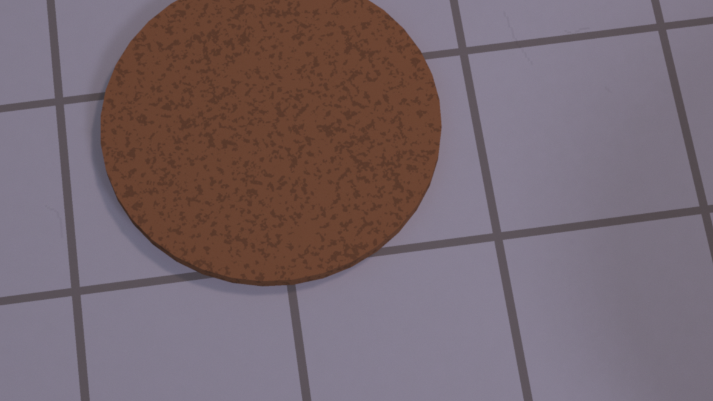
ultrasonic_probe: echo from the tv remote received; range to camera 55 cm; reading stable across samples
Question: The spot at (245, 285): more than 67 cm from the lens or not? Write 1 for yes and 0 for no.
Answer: 0

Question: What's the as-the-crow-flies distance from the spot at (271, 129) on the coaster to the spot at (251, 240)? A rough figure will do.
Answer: 3 cm.

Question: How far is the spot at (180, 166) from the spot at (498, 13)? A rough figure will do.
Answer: 10 cm.

